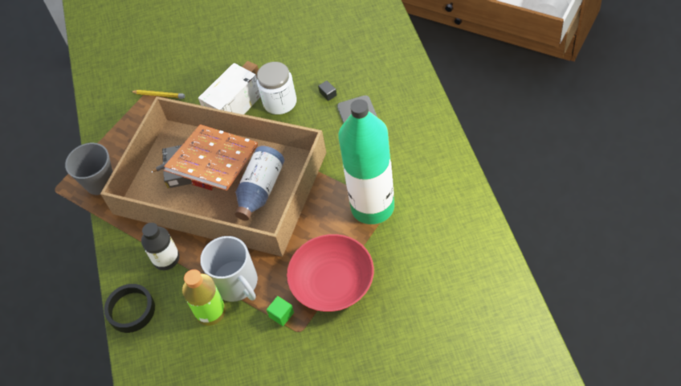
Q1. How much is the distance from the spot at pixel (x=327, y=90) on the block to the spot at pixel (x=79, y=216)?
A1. 1.33 m or so.

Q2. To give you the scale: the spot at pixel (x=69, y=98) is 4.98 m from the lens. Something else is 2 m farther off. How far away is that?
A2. That would be 6.98 m.

